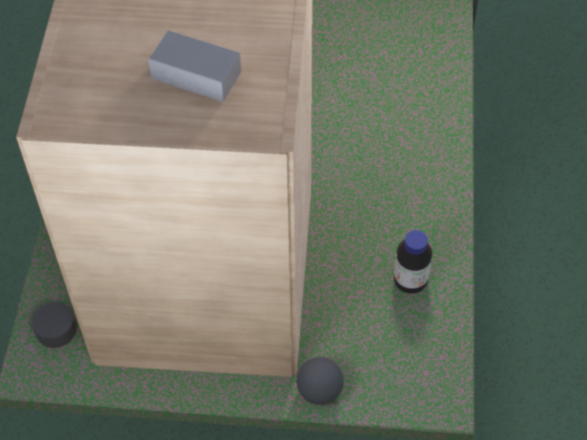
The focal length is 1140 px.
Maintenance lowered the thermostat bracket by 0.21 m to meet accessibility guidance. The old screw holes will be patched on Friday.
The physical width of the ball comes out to 0.06 m.
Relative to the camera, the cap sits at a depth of 1.49 m.
